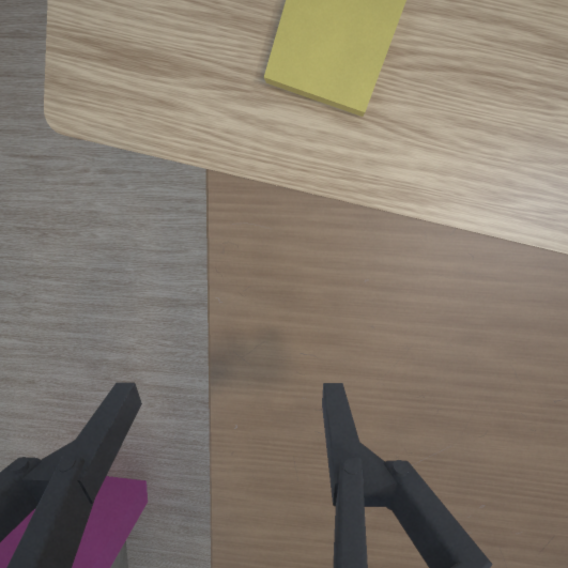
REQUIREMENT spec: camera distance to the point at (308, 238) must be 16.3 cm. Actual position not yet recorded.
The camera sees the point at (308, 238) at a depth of 18.8 cm.
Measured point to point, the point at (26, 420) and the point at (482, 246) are 170.6 cm apart.
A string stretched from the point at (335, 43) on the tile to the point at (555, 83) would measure 10.9 cm.
